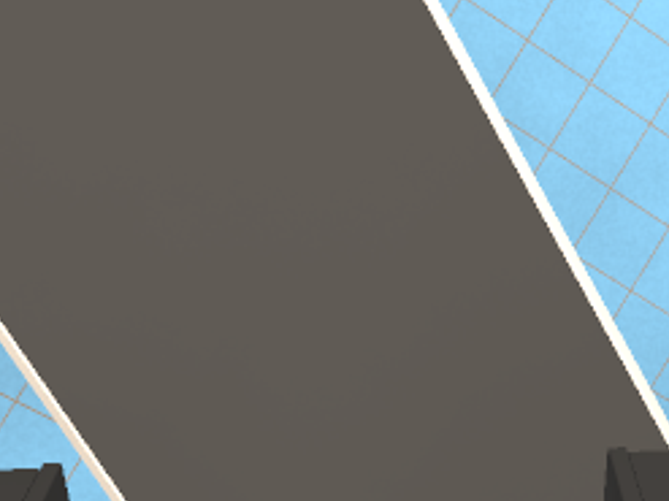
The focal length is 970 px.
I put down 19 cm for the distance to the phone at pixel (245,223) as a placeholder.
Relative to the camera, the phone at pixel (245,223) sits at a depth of 12.8 cm.
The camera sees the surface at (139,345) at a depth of 13 cm.
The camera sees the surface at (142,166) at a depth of 12.6 cm.
